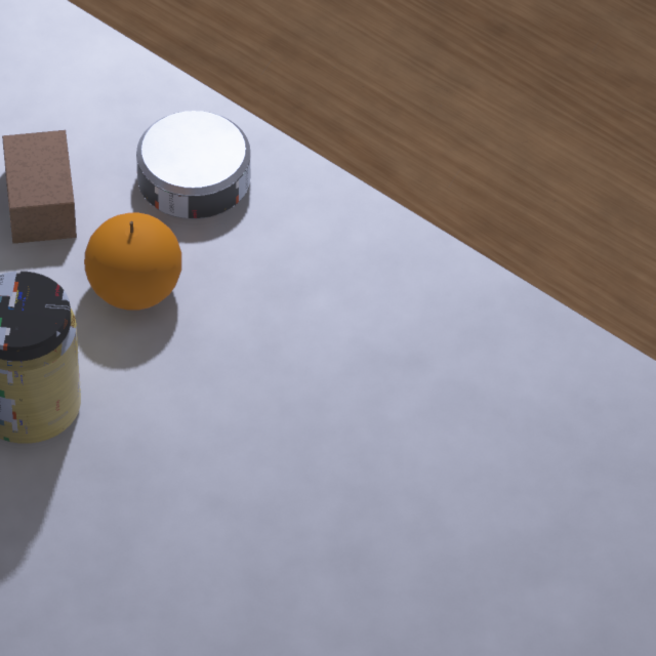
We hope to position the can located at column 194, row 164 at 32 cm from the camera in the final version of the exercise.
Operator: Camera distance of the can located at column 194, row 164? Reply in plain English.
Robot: Approximately 210 cm.
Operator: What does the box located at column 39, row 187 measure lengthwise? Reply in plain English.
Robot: 8 cm, roughly.
